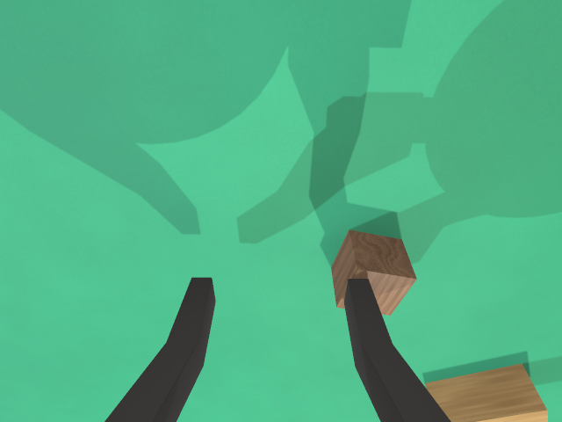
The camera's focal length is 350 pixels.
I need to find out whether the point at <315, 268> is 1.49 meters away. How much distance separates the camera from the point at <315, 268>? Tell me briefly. Approximately 0.13 meters.
